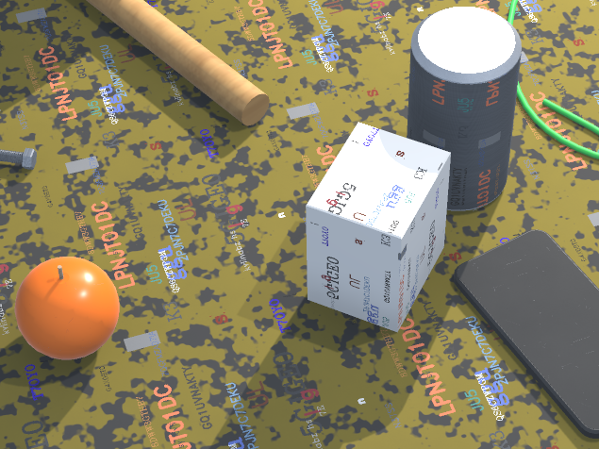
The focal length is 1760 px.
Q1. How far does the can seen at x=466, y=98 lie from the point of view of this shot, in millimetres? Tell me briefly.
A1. Maybe 1040 millimeters.

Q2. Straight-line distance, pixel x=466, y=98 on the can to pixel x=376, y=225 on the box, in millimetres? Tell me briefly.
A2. It's about 102 millimeters.

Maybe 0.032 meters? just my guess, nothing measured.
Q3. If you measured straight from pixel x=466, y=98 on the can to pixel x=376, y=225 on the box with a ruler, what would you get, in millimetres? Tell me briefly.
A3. Approximately 102 millimeters.

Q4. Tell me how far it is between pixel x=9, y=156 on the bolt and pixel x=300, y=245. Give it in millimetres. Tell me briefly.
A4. It's about 202 millimeters.

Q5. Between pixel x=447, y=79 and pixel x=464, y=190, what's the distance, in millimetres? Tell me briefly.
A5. I'd say 95 millimeters.

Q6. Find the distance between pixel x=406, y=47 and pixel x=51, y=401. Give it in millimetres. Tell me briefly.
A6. Estimated: 368 millimeters.

